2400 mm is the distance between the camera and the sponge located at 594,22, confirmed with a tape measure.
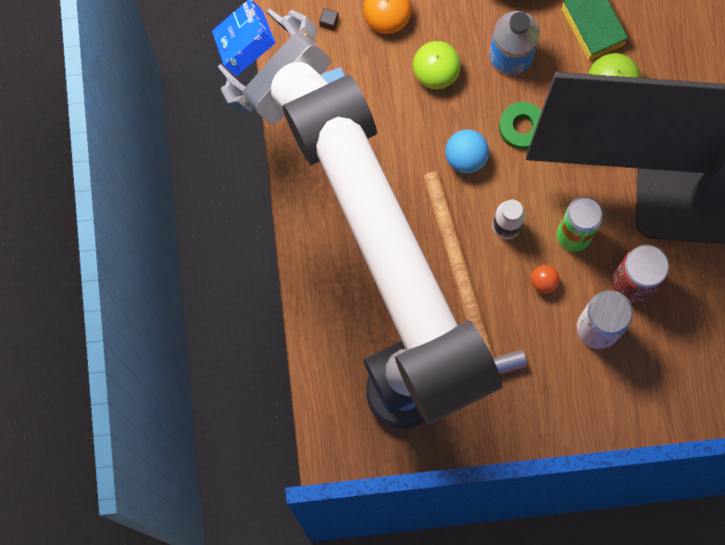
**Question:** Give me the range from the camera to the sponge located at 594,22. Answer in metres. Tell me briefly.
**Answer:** Based on your figure, 2.4 meters.

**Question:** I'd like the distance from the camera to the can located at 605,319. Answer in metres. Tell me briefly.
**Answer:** 2.21 meters.

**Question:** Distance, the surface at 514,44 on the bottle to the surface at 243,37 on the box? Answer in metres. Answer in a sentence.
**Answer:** It comes to 0.44 meters.

